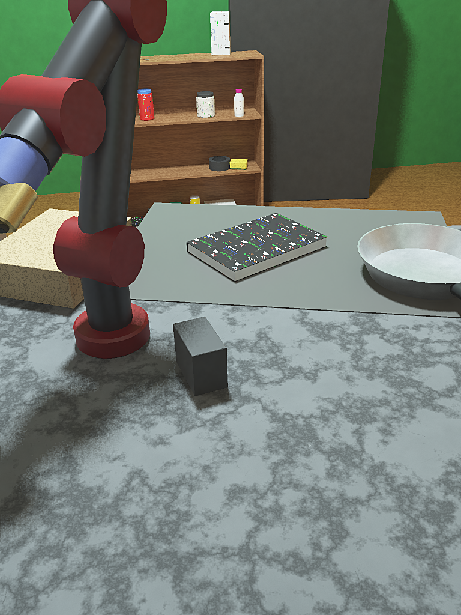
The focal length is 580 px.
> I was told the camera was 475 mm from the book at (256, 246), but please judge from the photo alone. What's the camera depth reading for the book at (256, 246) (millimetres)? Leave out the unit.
1117
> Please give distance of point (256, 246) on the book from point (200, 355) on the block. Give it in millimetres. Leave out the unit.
415
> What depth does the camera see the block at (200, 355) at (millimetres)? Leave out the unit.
753
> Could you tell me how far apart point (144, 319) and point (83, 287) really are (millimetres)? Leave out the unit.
105
